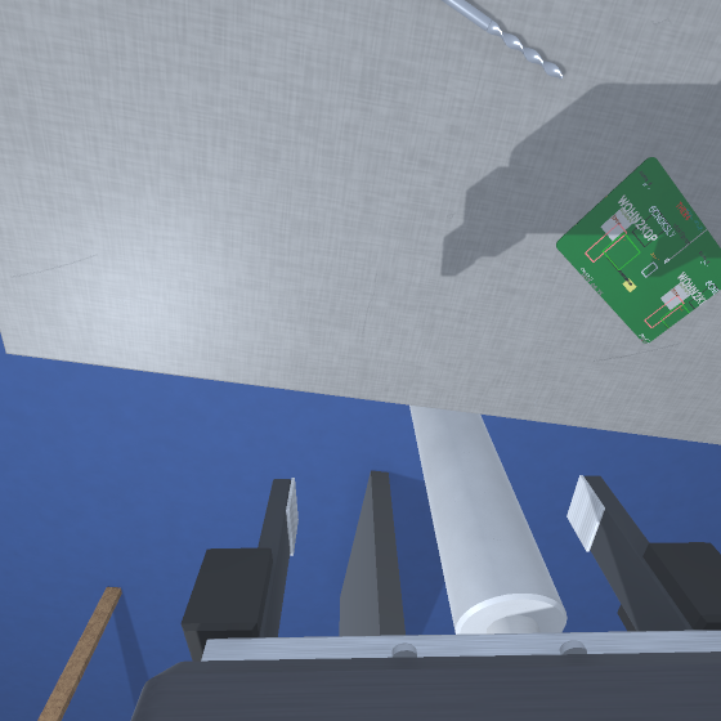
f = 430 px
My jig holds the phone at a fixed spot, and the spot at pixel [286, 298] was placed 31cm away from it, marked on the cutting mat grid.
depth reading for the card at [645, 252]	29.8cm
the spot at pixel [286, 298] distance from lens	31cm
